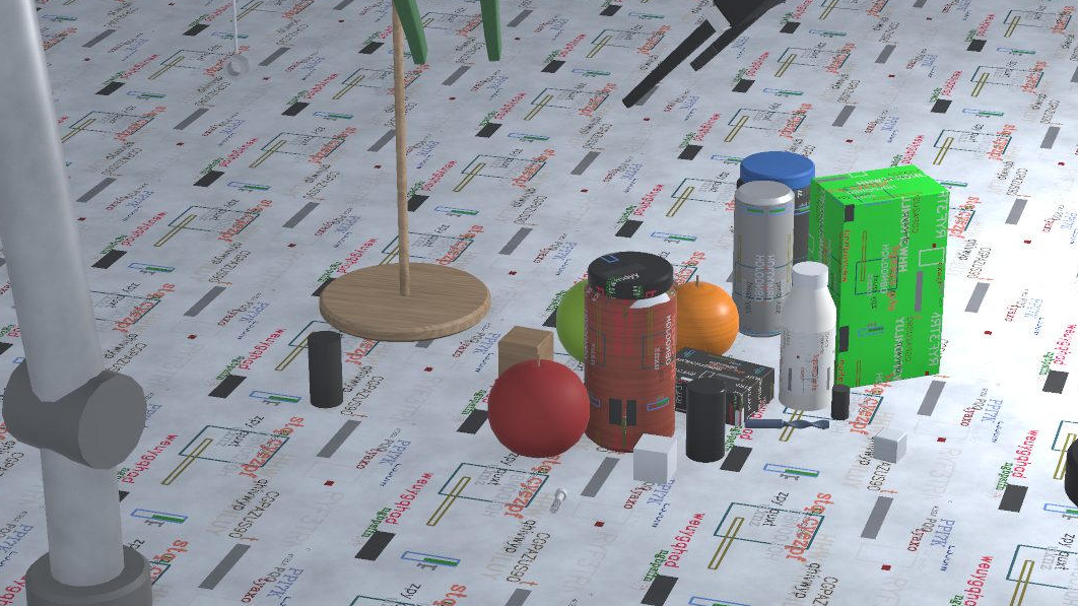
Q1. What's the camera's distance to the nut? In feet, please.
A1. About 7.4 feet.

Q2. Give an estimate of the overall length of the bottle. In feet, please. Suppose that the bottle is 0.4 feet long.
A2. 0.4 feet.

